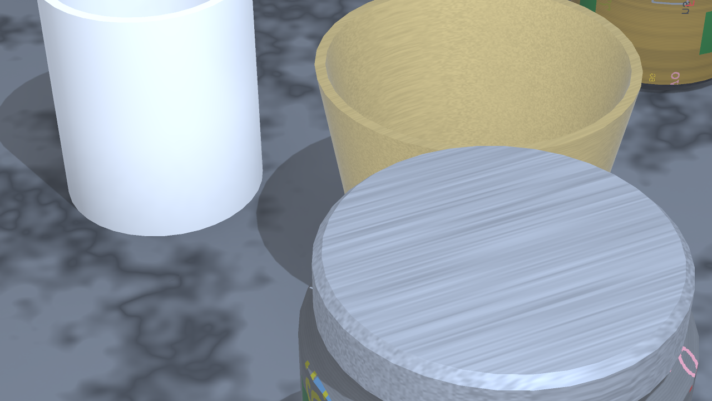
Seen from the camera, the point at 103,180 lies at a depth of 43.4 centimeters.
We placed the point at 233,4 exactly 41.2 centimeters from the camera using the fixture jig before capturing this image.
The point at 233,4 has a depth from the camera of 41.2 centimeters.
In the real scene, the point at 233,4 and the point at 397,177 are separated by 13.8 centimeters, point to point.
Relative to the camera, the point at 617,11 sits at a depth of 49.5 centimeters.
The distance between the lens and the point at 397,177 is 29.3 centimeters.
